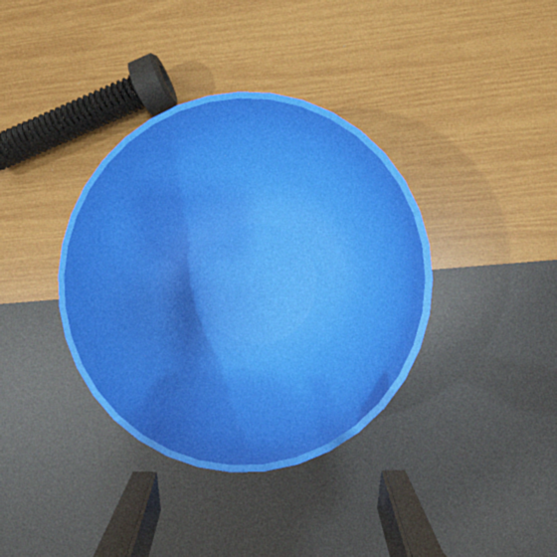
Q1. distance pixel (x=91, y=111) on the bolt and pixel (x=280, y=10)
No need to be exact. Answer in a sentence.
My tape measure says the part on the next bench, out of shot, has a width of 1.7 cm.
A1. Taking depth into account, pixel (x=91, y=111) on the bolt and pixel (x=280, y=10) are 13 cm apart.

